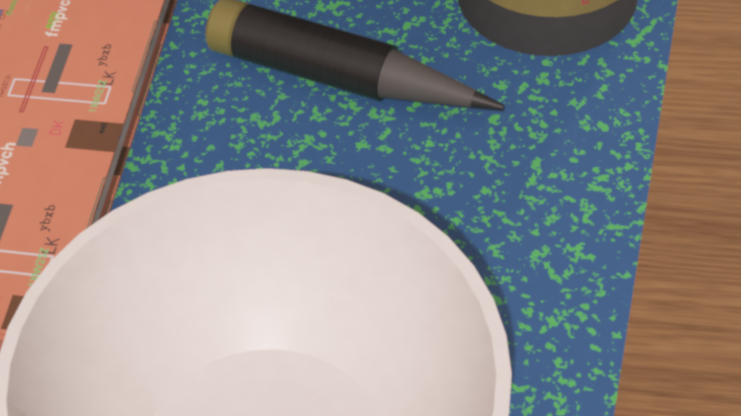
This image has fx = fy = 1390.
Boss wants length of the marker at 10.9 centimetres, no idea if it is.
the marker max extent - 8.5 centimetres
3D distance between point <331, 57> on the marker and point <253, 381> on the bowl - 9.7 centimetres
